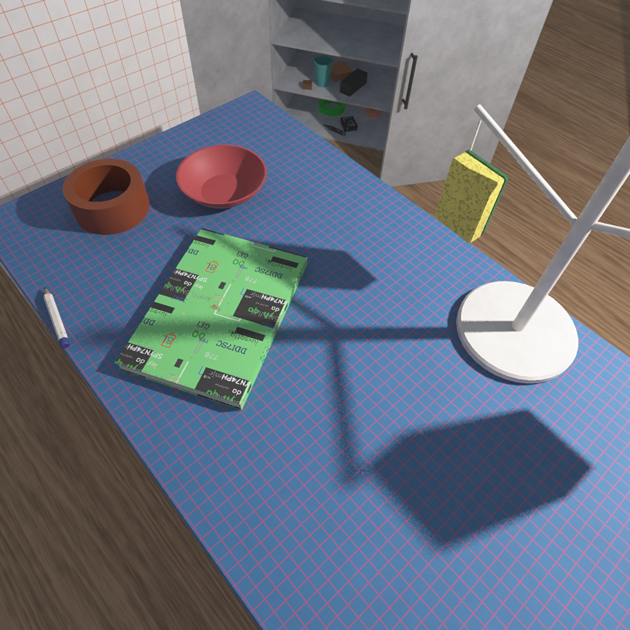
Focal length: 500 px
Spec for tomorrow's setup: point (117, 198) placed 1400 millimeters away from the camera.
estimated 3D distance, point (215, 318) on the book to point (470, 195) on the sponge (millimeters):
324
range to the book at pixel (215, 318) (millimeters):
612
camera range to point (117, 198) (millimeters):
681
